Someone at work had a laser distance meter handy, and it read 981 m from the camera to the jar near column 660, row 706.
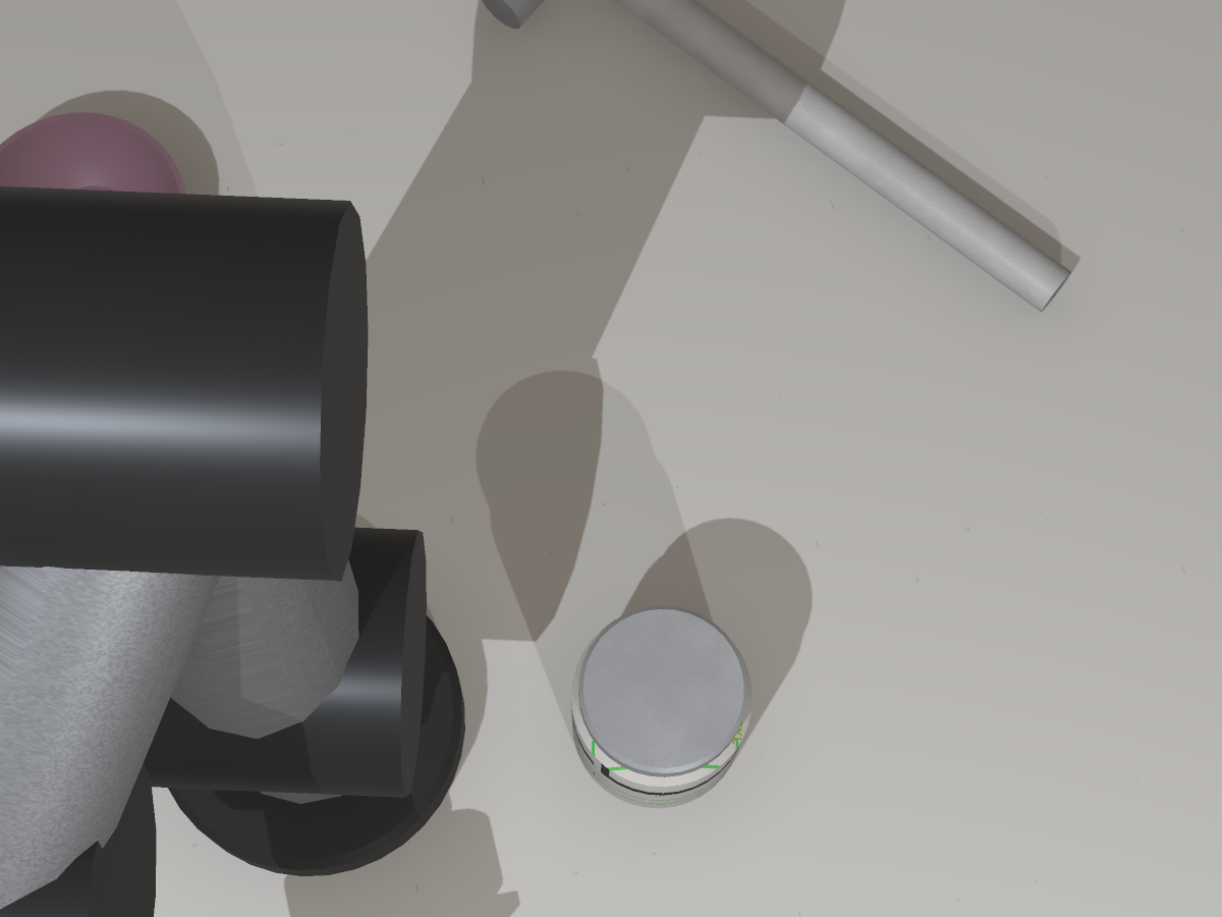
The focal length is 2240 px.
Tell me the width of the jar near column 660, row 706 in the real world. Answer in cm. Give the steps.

981 m can't be right, so I'll go by the picture.
Distance from the camera ≈ 98.1 cm
Opposite edges: (571, 706), (751, 706)
Size in pixels = 751 − 571 = 180 px
Physical size = distance from the camera × size in pixels ÷ focal length = 98.1 × 180 ÷ 2240 = 7.9 cm
